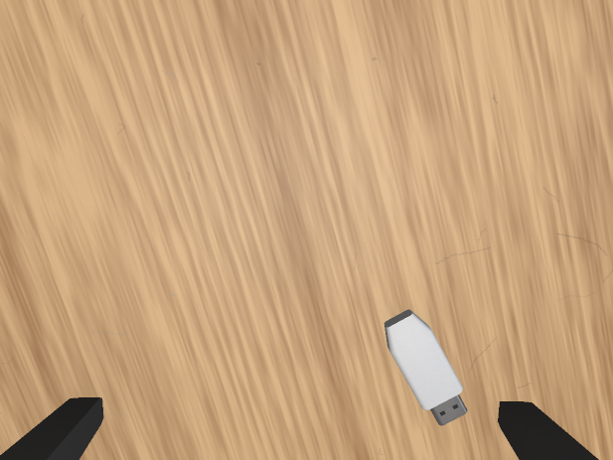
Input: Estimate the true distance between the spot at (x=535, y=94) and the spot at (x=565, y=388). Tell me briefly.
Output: About 3 inches.
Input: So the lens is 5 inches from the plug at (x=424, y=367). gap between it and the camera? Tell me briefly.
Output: It's 5 inches.
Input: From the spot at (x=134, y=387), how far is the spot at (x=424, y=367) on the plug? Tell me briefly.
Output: 3 inches
